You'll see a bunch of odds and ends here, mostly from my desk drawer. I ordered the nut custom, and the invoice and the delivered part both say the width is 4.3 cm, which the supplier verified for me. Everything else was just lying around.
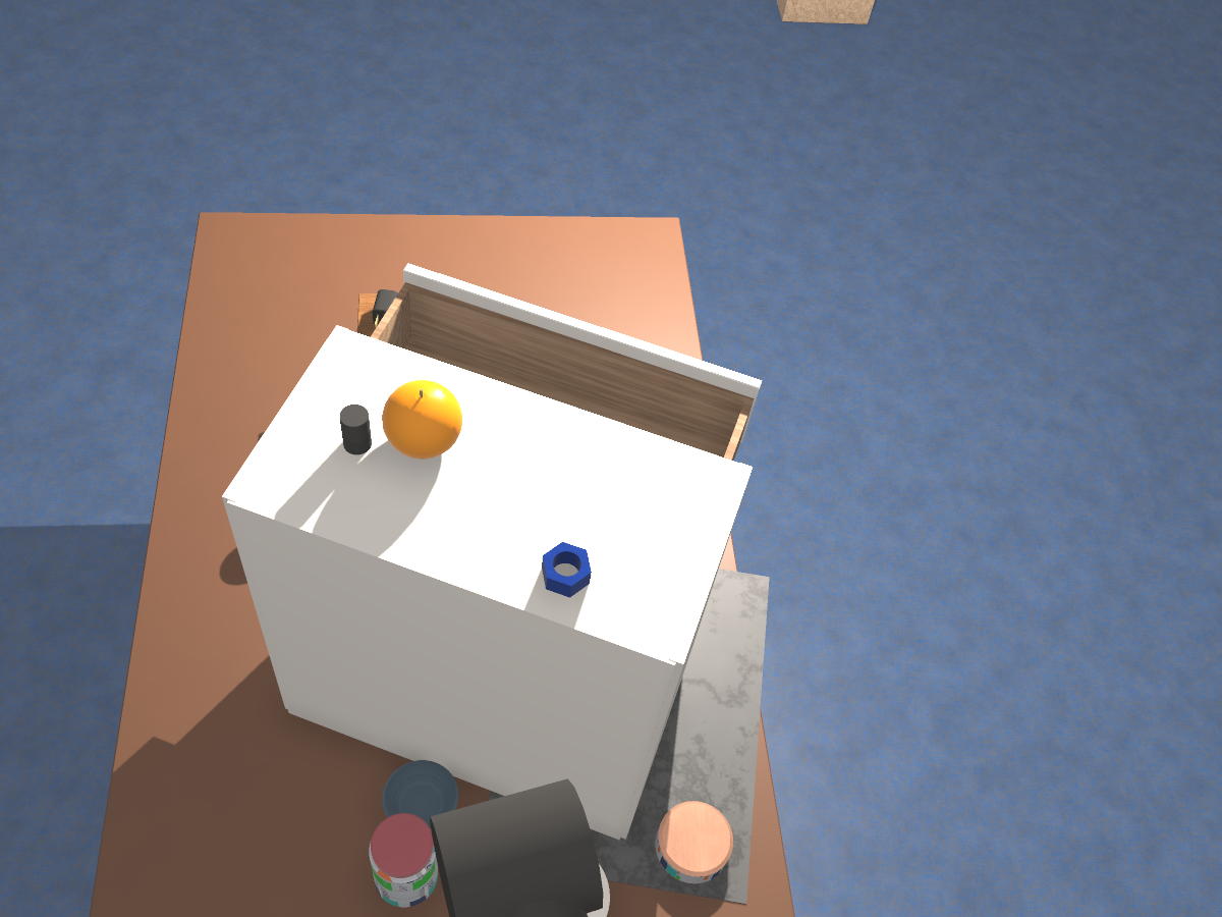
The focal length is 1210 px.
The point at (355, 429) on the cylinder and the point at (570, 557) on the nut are 22.4 cm apart.
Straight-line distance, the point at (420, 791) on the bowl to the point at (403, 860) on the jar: 16 cm.
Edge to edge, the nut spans 4.3 cm.
